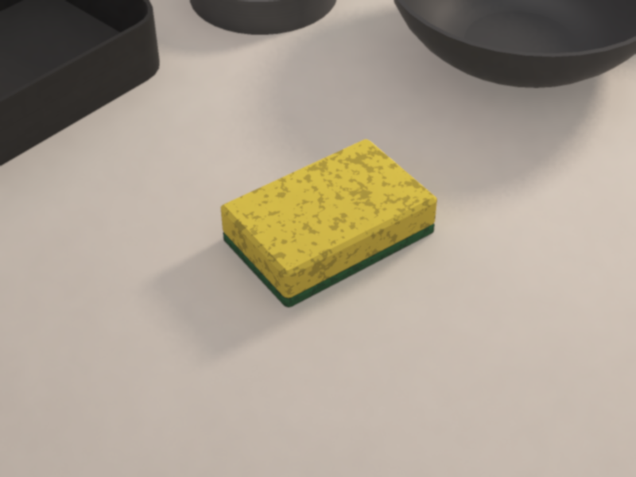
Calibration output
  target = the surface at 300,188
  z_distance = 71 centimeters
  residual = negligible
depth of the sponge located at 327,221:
68.7 centimeters
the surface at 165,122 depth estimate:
81.1 centimeters
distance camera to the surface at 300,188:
71 centimeters
